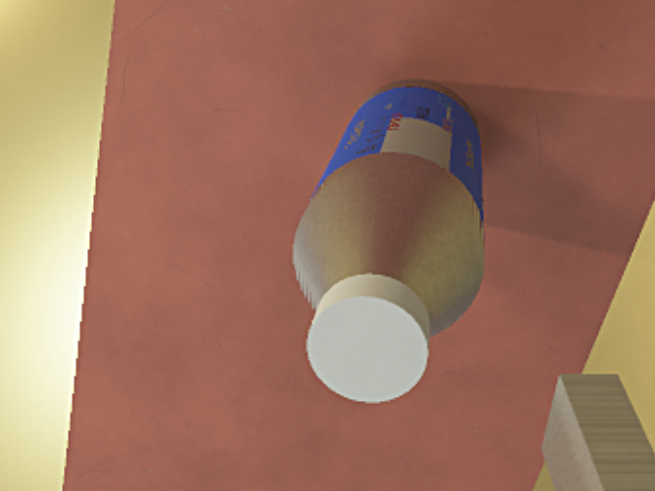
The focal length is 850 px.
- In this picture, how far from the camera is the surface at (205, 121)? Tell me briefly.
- It's 15.2 inches away.
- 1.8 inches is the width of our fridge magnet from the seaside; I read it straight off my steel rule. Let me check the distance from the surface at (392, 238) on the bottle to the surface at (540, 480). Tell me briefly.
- Roughly 10 inches in a straight line.
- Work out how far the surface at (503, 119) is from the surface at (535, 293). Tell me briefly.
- About 3.3 inches apart.
